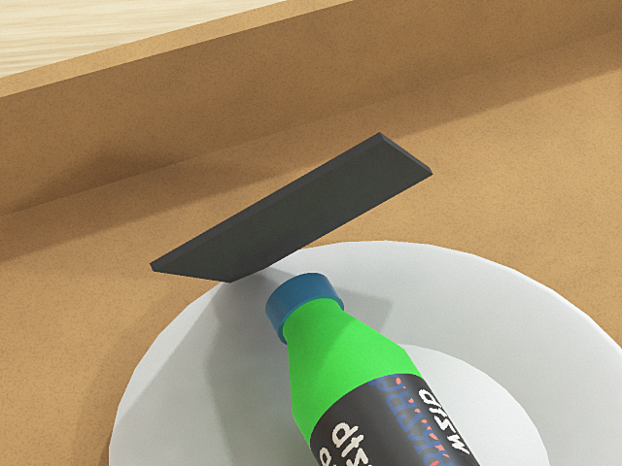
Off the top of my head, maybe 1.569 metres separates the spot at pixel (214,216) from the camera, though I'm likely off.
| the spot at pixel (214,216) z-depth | 0.645 metres |
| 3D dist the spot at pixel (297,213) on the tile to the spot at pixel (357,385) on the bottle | 0.073 metres |
